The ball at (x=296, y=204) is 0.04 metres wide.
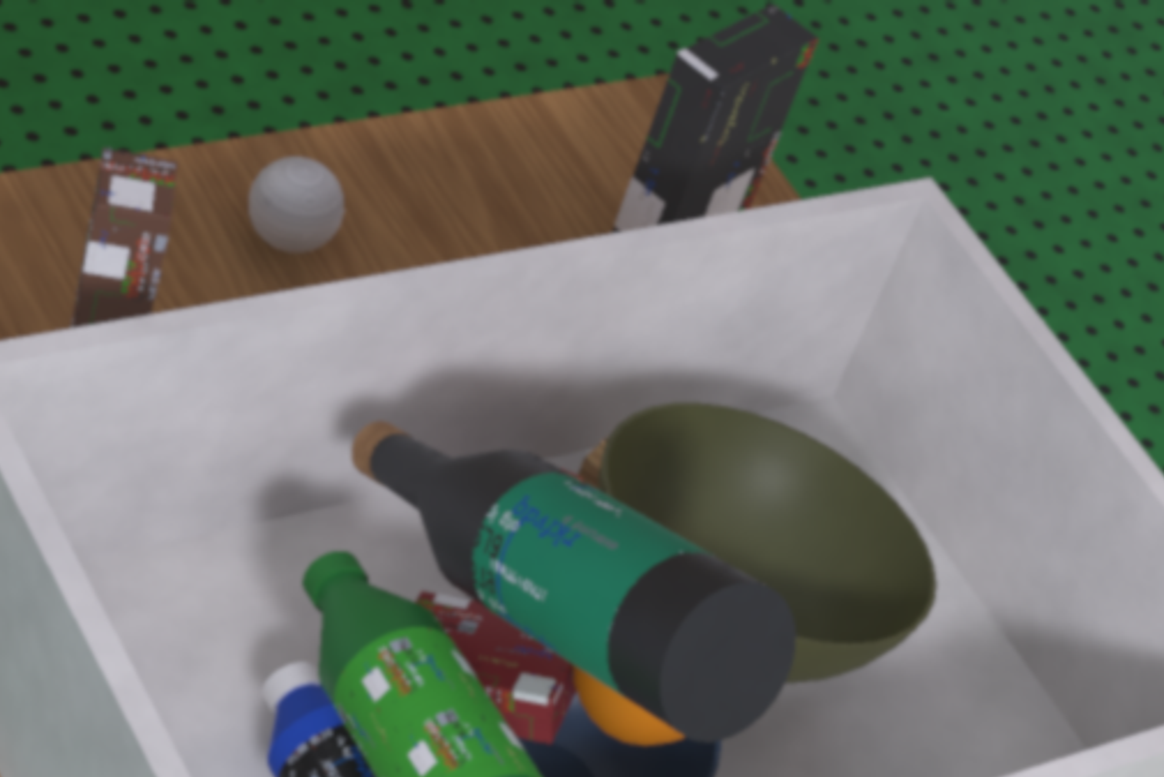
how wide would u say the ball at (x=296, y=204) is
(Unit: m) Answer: 0.04 metres wide.
